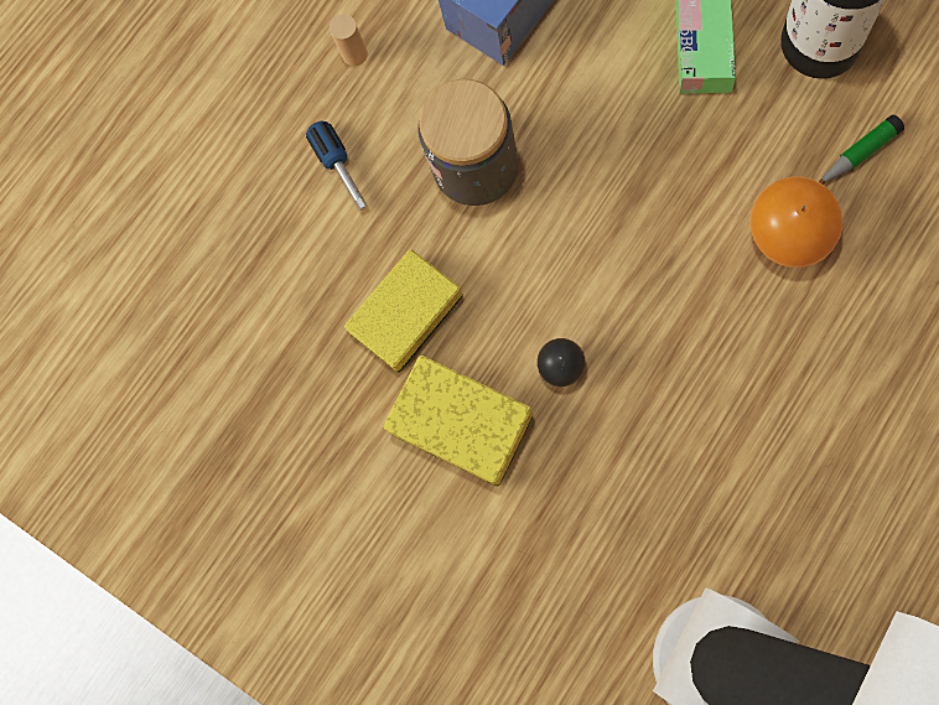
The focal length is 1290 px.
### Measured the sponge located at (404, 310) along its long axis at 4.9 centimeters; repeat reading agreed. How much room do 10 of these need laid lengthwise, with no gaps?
49 centimeters.

